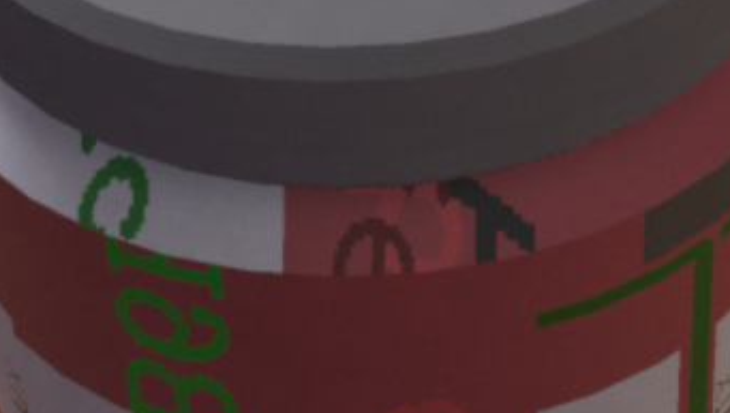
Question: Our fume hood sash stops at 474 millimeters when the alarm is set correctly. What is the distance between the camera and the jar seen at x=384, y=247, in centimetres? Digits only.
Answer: 22.4

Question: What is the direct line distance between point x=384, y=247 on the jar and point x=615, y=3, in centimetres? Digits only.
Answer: 2.8

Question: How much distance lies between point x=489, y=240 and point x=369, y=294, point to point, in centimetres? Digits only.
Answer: 1.1

